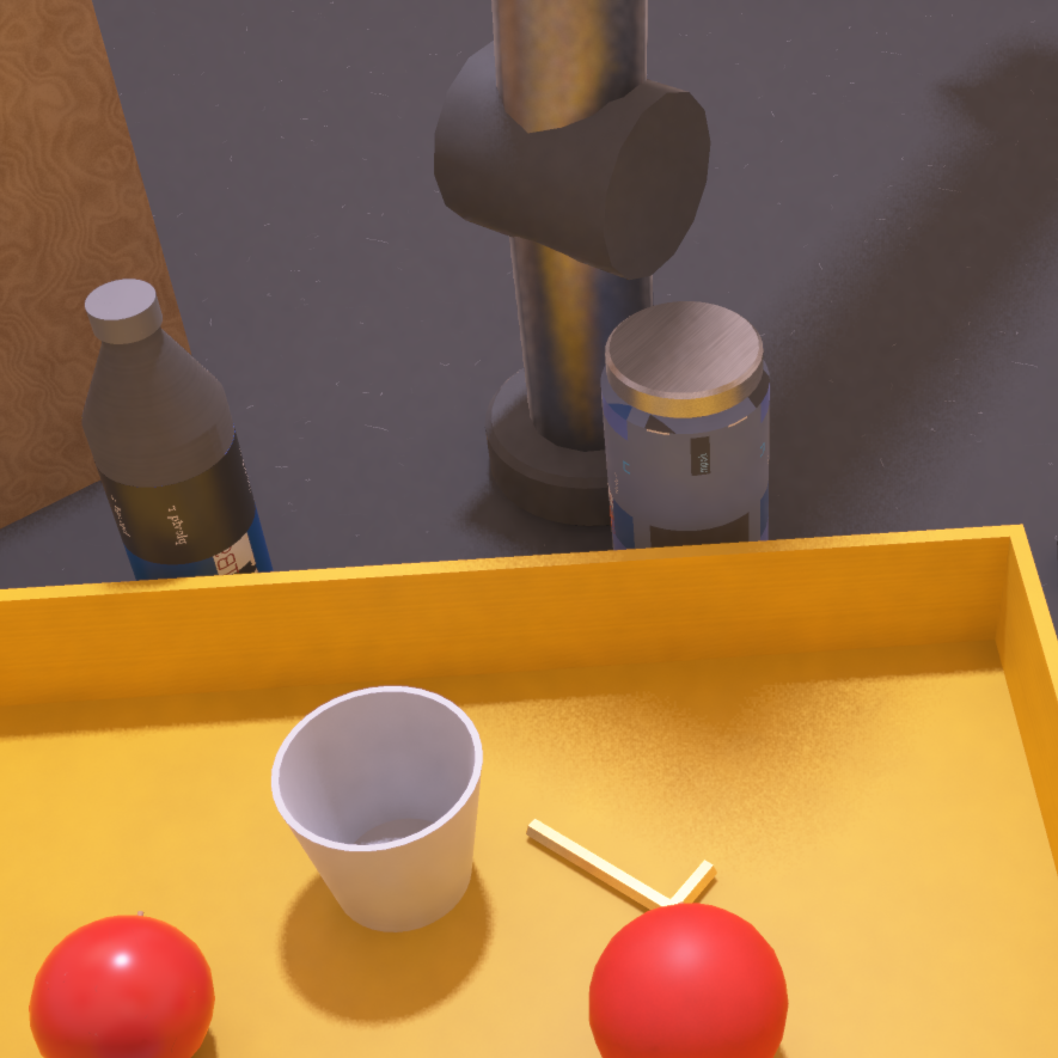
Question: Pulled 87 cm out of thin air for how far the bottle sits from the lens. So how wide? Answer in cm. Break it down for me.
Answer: Distance from the camera ≈ 78.3 cm
Opposite edges: (92, 454), (231, 416)
Size in the image = √((231 − 92)² + (454 − 416)²) = 144 px
Focal length ≈ 1730 px
True size = distance from the camera × size in the image ÷ focal length = 78.3 × 144 ÷ 1730 = 6.5 cm
